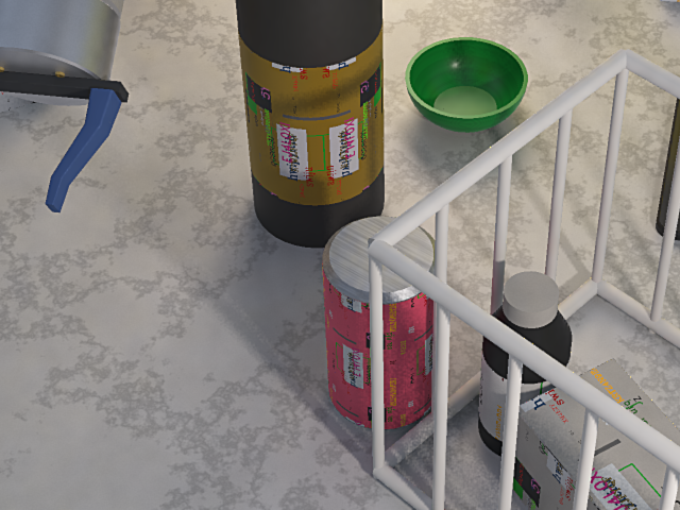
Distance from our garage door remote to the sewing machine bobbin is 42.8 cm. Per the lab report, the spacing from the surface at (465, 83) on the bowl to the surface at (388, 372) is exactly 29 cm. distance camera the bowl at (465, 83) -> 110.4 cm
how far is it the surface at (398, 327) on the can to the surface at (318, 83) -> 15.1 cm
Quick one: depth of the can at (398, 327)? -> 85.4 cm
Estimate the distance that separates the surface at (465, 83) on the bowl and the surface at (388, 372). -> 29 cm
